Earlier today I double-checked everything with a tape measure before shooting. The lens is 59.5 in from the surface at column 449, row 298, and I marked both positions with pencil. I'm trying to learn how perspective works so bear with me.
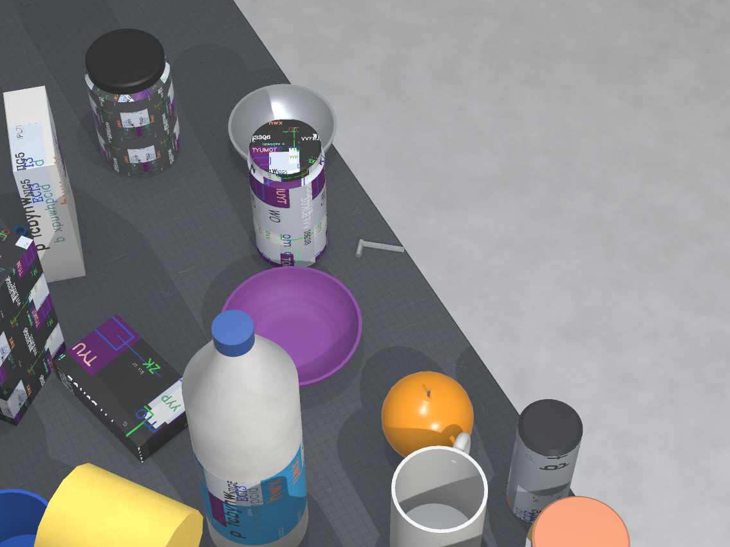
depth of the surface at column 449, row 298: 59.5 in
